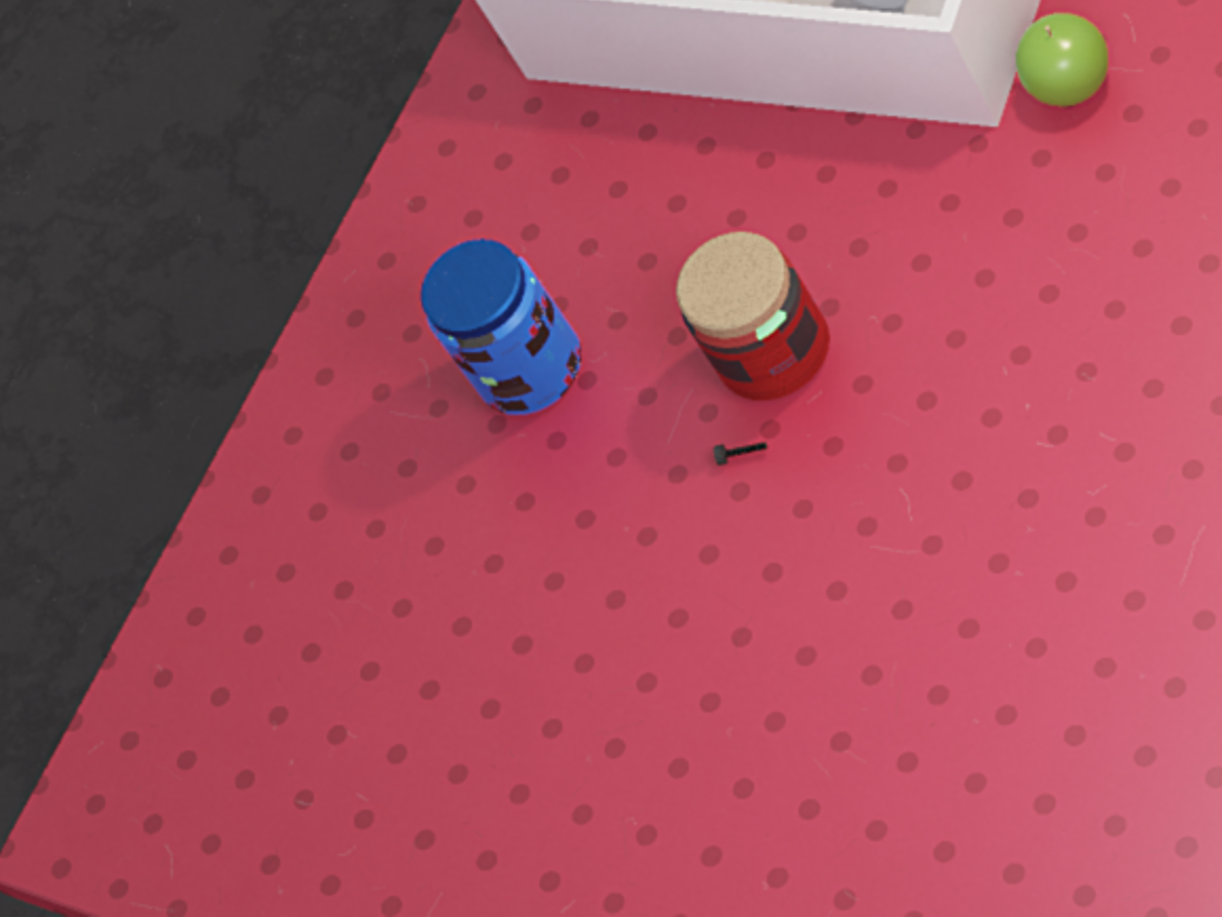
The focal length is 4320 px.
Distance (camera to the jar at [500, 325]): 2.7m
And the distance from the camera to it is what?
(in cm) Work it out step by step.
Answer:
Depth ~ 270.0 cm (your figure)
No estimate is needed, so the answer is 270.0 cm.
